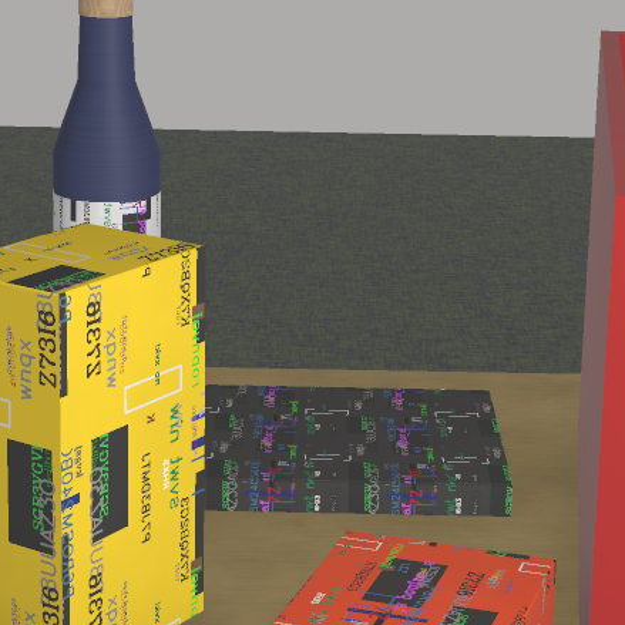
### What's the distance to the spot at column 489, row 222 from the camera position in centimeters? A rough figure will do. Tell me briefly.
The camera sees the spot at column 489, row 222 at a depth of 466 cm.

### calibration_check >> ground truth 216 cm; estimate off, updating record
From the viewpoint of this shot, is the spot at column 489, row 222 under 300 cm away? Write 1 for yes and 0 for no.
1

